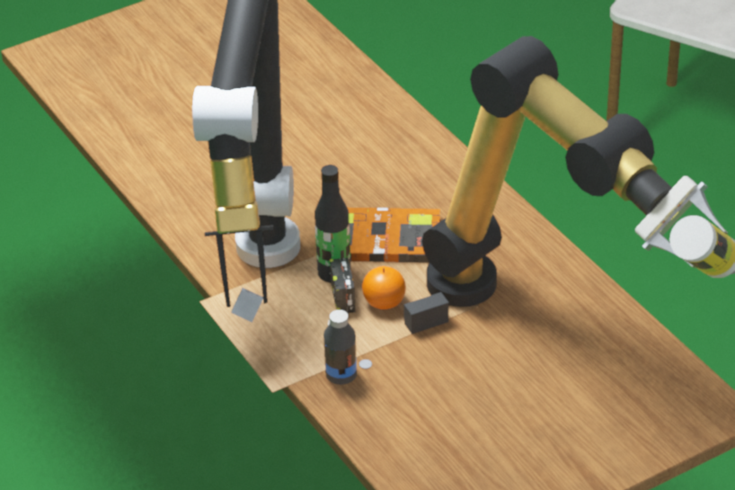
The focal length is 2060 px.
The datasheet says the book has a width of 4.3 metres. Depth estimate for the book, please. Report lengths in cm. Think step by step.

4.3 metres can't be right, so I'll go by the picture.
Real span ≈ 13.1 cm
Opposite edges: (349, 235), (422, 235)
Apparent span = 422 - 349 = 73 px
Distance from the camera = focal length * real span / apparent span = 2060 * 13.1 / 73 = 369.7 cm
